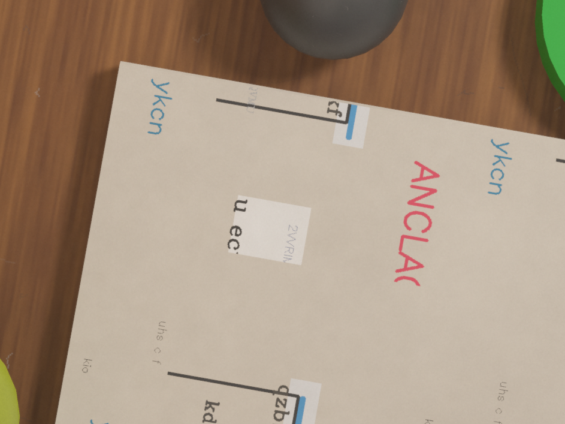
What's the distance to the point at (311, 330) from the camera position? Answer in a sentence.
The point at (311, 330) is at a depth of 102 centimetres.
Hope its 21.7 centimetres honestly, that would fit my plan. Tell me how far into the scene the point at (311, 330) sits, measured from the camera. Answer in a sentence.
The distance from the camera to the point at (311, 330) is 102 centimetres.
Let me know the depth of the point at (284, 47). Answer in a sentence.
Along the camera's viewing axis, the point at (284, 47) is 104 centimetres out.
